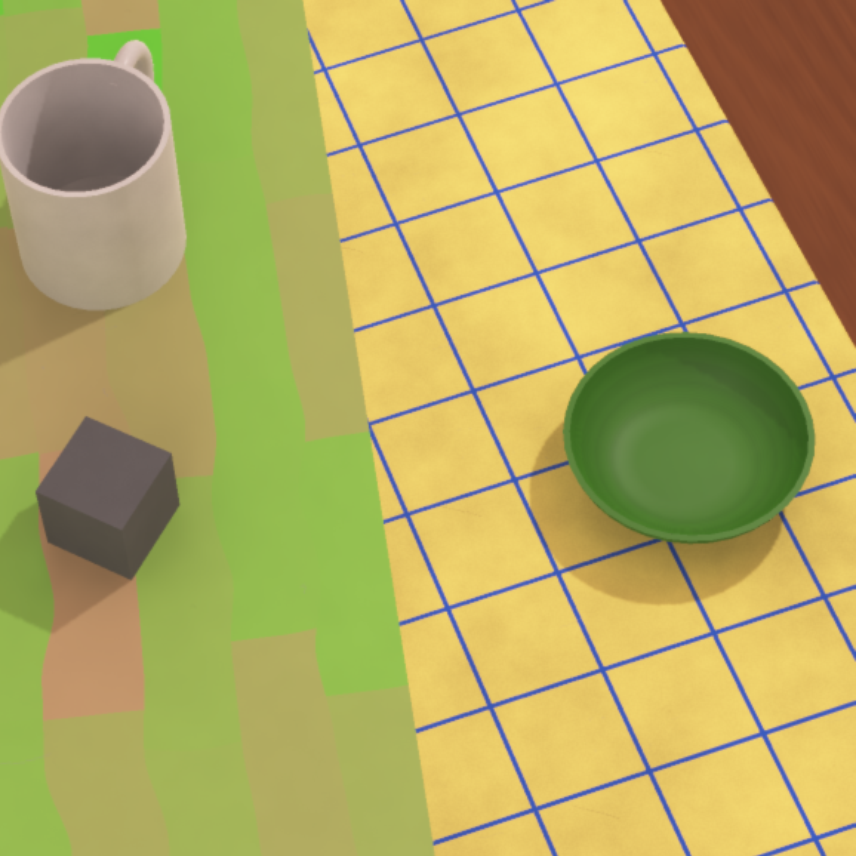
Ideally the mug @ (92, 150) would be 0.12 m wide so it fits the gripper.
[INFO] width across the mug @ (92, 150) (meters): 0.08
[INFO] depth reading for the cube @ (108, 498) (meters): 1.24
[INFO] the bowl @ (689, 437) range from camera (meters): 1.28
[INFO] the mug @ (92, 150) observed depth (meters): 1.37
